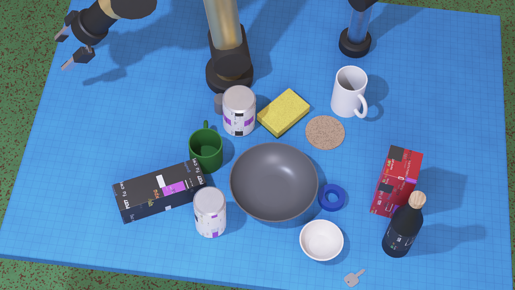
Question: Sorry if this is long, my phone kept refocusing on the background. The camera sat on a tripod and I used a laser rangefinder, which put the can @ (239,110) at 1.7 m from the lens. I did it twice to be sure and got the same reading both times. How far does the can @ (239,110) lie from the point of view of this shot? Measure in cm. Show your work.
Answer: Depth = 170.0 cm (as stated)
So the depth is 170.0 cm.
